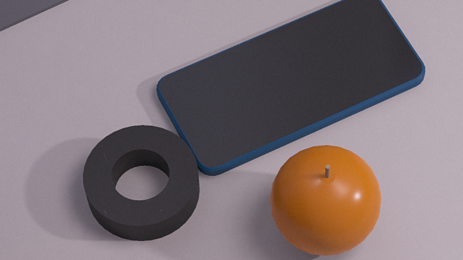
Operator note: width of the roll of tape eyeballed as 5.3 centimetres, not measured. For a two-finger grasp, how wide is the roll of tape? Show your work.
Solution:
Distance from the camera ~ 72.3 cm
Edge pixels: (87, 196), (197, 169)
Size in the image = sqrt((197 - 87)**2 + (196 - 169)**2) = 113 px
Focal length ~ 1320 px
Actual size = distance from the camera * size in the image / focal length = 72.3 * 113 / 1320 = 6.2 cm
